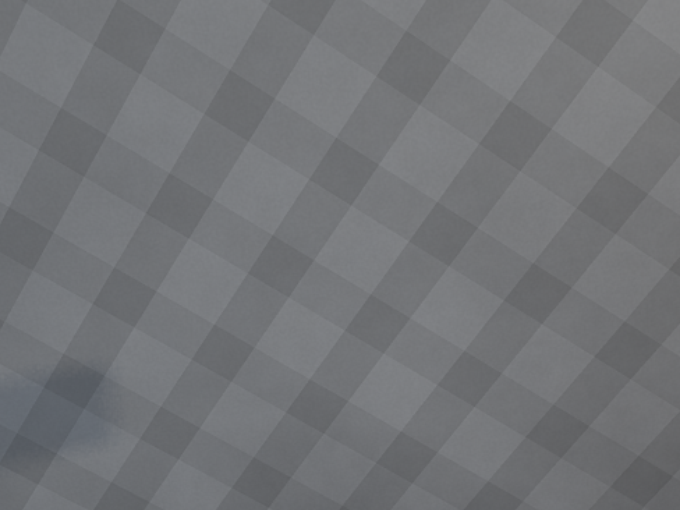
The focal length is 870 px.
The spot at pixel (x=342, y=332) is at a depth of 21.6 cm.
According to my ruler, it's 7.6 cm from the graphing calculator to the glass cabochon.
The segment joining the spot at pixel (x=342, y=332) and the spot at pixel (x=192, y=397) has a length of 4.3 cm.
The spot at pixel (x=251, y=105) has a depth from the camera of 19.6 cm.
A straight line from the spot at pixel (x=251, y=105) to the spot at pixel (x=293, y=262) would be 3.9 cm long.
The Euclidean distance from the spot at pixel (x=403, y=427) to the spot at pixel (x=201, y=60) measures 10.5 cm.
